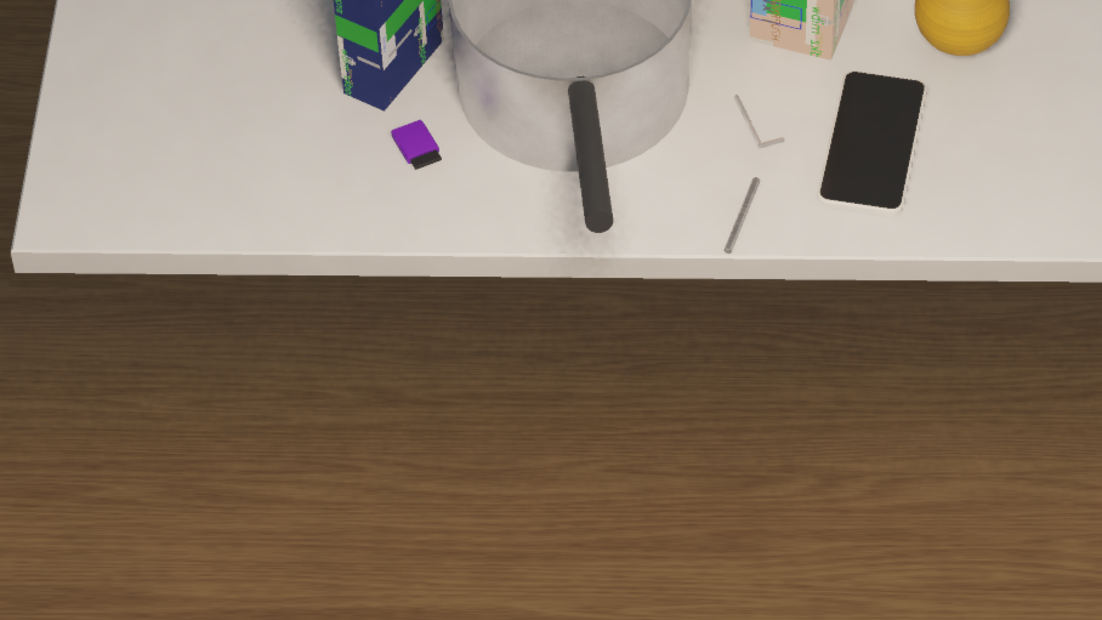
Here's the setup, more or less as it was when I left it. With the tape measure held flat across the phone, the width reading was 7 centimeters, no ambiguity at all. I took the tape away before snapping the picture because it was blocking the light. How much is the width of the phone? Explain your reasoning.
Actual span = 7.0 cm, as given
There's nothing to calculate: the width is 7.0 cm.
